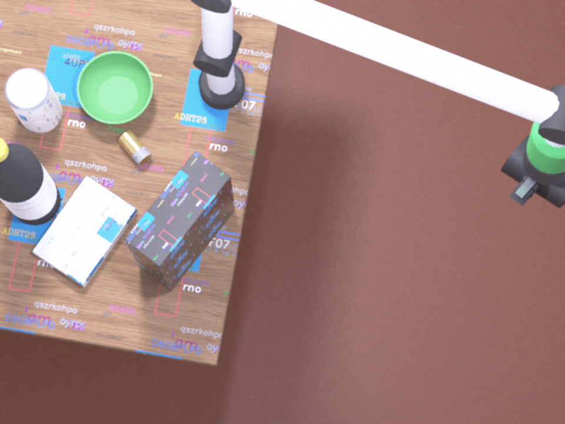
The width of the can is 6 centimeters.
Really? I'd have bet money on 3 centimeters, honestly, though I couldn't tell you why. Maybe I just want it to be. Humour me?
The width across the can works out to 6 centimeters.
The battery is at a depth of 197 centimeters.
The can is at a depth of 188 centimeters.
